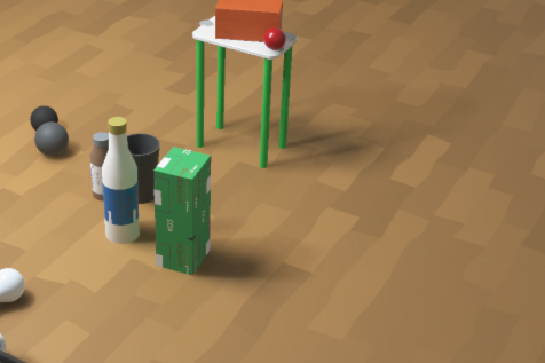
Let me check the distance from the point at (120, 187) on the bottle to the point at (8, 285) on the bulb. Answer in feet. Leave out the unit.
0.8
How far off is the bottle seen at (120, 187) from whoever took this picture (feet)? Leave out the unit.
5.7
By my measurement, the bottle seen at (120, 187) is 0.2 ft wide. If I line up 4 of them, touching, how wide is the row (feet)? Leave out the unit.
0.8
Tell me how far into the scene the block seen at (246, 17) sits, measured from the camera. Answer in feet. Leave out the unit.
6.5
